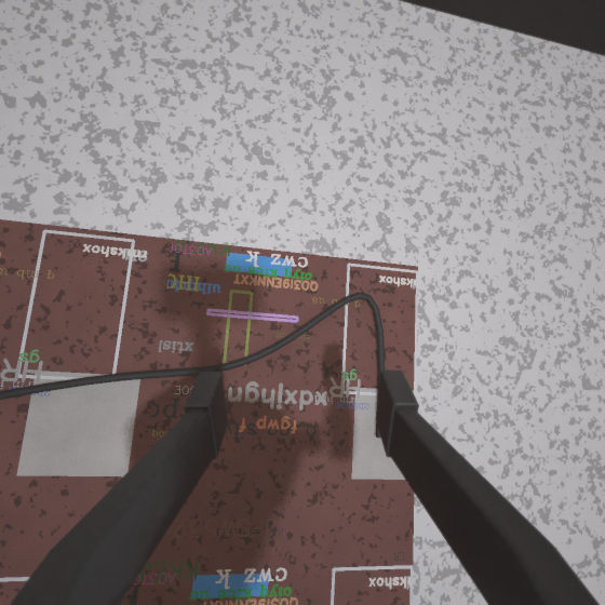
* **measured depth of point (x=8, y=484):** 178 mm.
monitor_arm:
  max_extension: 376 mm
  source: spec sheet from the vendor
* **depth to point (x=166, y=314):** 203 mm.
